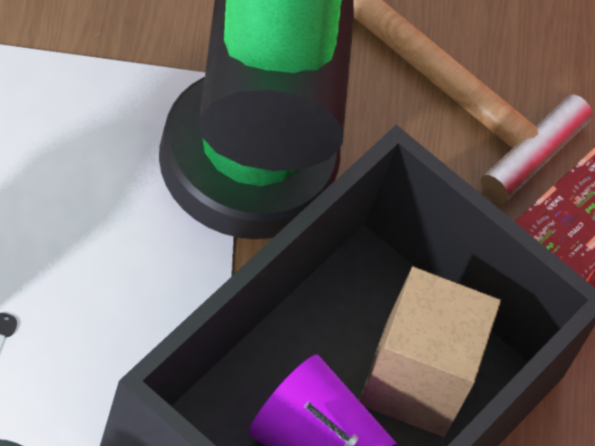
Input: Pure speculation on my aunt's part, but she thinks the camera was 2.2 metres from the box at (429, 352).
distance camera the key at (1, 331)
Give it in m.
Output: 1.9 metres
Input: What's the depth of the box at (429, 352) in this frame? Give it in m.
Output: 1.8 metres
